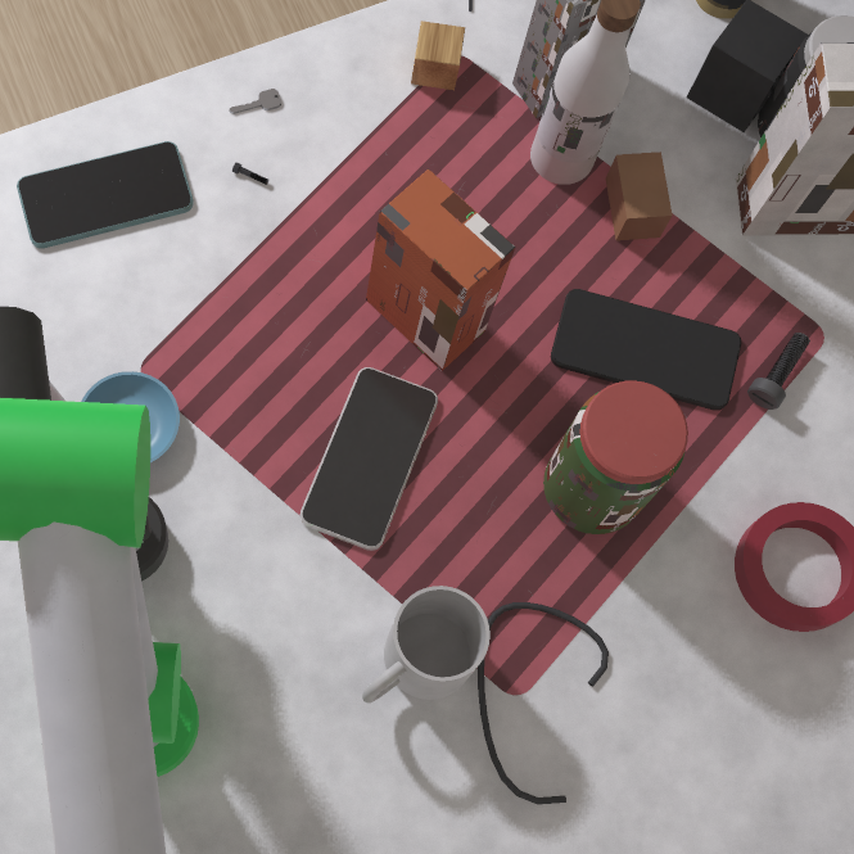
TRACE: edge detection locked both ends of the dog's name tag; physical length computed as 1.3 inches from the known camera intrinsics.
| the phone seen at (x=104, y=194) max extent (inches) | 6 |
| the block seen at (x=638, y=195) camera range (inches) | 50 |
